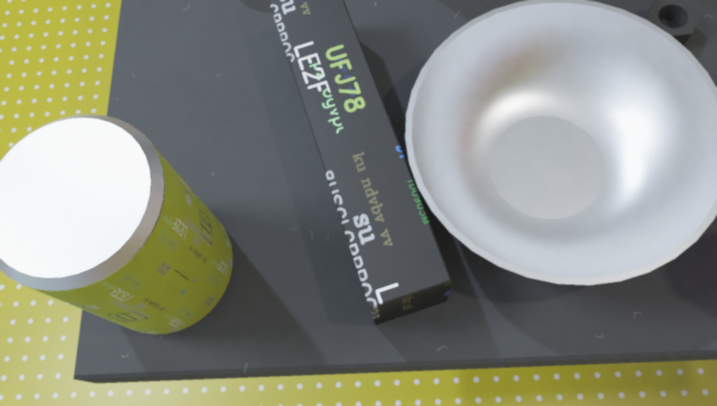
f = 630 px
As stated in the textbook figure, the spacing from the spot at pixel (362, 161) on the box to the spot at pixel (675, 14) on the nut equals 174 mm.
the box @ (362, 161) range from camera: 254 mm.
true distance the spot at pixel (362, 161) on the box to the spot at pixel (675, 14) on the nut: 174 mm.
